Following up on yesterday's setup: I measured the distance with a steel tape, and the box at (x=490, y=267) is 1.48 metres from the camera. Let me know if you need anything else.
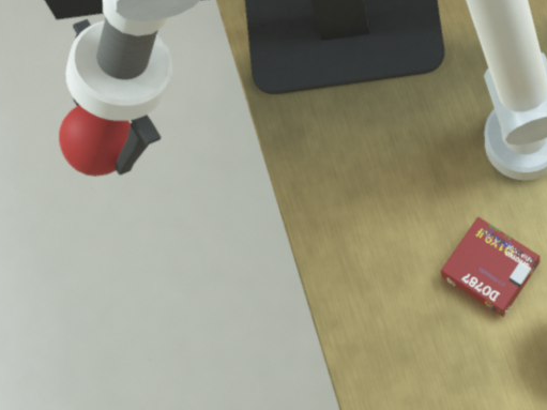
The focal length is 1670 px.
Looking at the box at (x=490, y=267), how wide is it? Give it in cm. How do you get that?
Distance ~ 148.0 cm (as stated)
Endpoints: (458, 245), (522, 287)
Size in pixels = sqrt((522 - 458)**2 + (287 - 245)**2) = 77 px
Actual size = distance * size in pixels / focal length = 148.0 * 77 / 1670 = 6.8 cm
